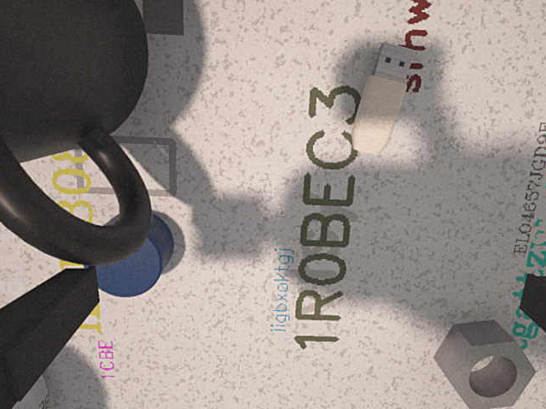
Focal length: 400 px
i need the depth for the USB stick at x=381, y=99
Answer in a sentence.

The USB stick at x=381, y=99 is at a depth of 0.148 m.

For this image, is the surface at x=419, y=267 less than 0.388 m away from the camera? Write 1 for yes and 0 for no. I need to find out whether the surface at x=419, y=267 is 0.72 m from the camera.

1.

